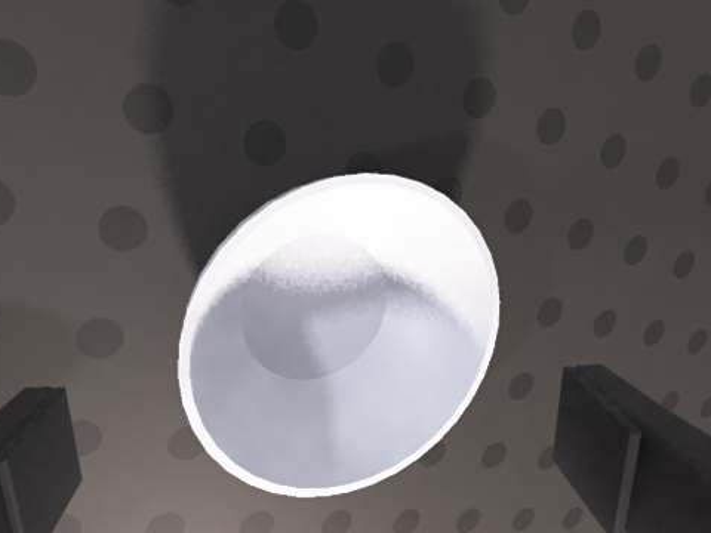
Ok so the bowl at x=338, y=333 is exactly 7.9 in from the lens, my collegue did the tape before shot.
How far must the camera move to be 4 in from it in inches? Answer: 3.9
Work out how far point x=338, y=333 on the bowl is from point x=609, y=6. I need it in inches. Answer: 6.5
